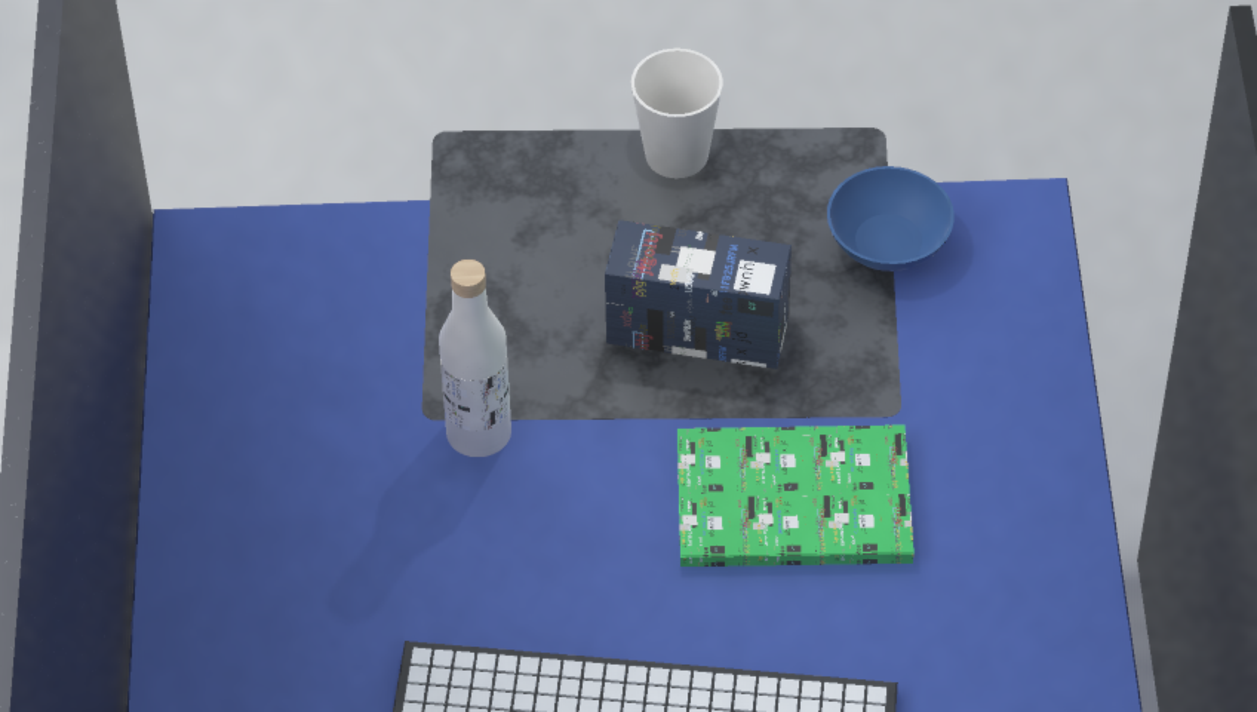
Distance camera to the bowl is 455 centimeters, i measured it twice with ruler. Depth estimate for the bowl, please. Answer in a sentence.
The distance between the lens and the bowl is 455 centimeters.
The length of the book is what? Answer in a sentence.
The true length of the book, not its pixel size, is 26 centimeters.
